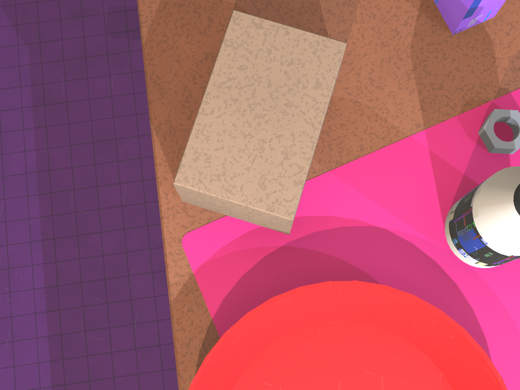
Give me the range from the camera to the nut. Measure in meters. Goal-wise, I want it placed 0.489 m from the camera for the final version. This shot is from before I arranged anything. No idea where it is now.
Its depth is about 0.667 m.
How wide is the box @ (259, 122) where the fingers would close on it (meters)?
Approximately 0.089 m.
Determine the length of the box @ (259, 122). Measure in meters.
I'd say 0.15 m.
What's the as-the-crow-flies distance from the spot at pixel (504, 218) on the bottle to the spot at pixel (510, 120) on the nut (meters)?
I get 0.152 m.
